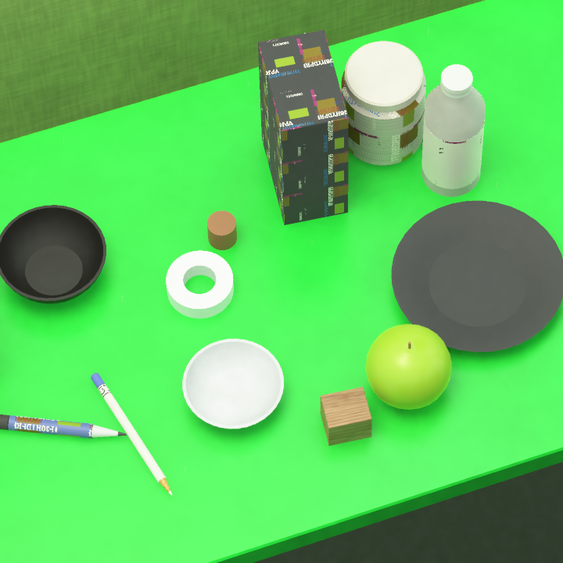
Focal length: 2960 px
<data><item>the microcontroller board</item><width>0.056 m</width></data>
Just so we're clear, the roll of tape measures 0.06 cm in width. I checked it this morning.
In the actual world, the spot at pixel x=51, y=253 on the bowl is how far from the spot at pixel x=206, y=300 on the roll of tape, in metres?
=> roughly 0.16 m
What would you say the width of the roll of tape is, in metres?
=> That 0.06 cm doesn't fit this picture. I'd estimate 0.06 m.
